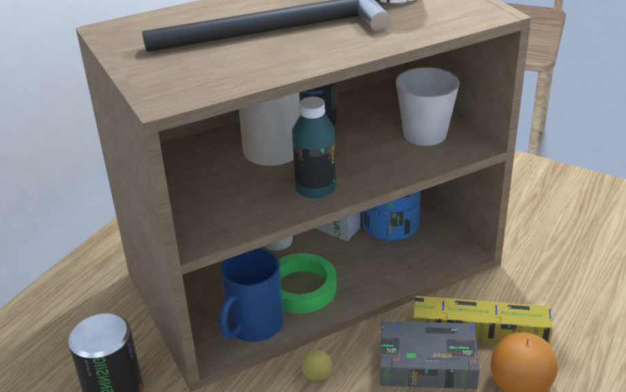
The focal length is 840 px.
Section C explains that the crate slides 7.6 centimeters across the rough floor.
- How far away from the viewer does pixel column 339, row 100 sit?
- 127.1 centimeters
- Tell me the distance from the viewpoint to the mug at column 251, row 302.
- 109.5 centimeters
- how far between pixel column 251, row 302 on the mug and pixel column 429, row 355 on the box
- 24 centimeters
